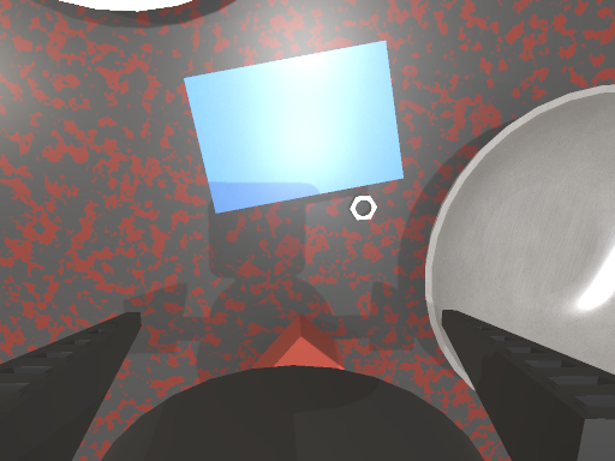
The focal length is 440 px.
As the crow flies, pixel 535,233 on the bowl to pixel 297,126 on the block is 16 centimeters.
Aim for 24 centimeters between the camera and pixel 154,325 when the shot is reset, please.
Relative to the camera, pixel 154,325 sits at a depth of 25 centimeters.
